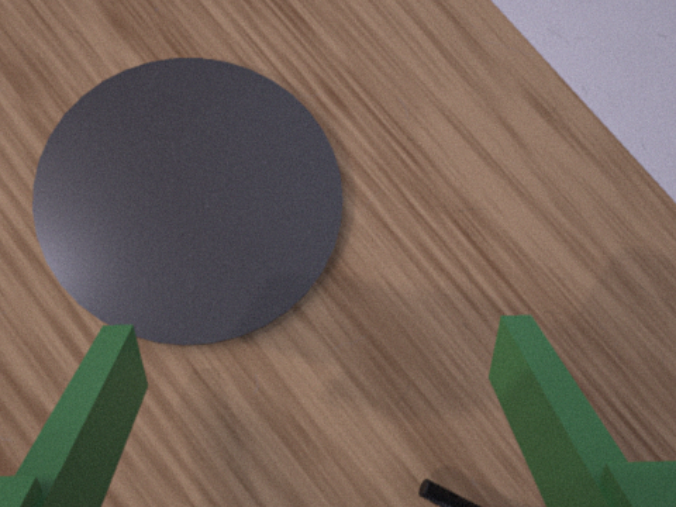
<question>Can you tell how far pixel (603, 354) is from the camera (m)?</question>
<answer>0.179 m</answer>
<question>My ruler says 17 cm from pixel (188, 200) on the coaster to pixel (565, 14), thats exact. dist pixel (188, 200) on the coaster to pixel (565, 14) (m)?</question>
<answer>0.17 m</answer>
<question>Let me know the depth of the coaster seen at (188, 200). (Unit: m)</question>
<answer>0.17 m</answer>
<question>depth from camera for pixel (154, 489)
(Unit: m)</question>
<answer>0.149 m</answer>
